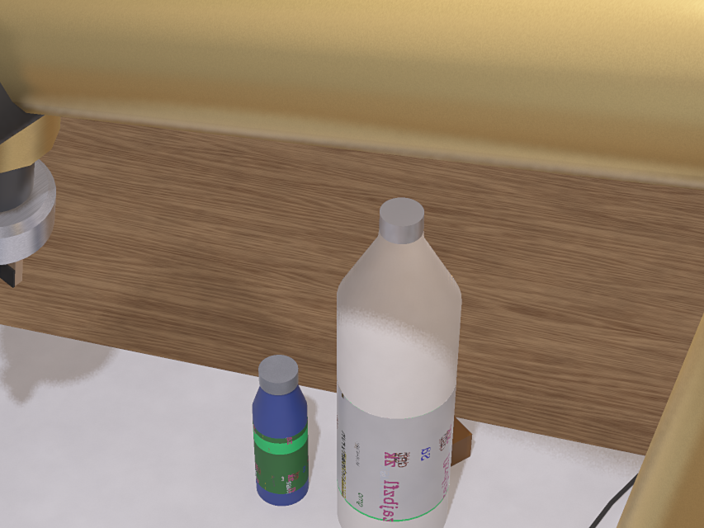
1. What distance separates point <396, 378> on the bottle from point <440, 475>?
It's about 0.128 m.
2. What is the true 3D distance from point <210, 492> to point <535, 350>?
It comes to 1.369 m.
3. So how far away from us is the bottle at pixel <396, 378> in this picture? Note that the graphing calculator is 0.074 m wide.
That's 1.123 m.
